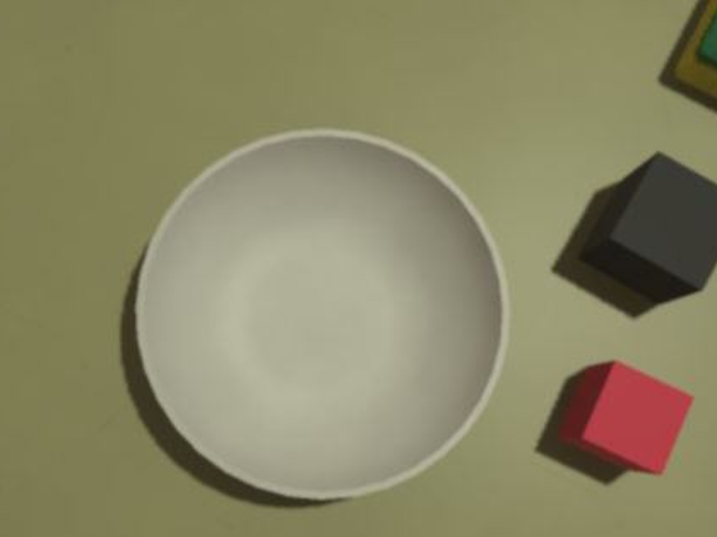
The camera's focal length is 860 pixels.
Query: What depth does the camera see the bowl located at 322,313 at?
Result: The bowl located at 322,313 sits about 391 mm away.
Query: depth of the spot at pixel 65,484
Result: Roughly 373 mm.
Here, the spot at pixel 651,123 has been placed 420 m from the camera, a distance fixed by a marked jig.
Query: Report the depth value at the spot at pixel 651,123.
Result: I think there's been a mix-up: it looks like 422 mm, not 420 m.
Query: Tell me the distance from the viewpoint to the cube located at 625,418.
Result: About 360 mm.
